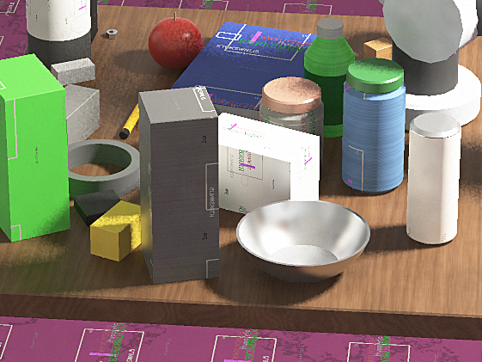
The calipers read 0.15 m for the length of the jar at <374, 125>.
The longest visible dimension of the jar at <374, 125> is 0.15 m.
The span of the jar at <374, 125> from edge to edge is 0.07 m.
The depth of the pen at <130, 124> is 2.94 m.
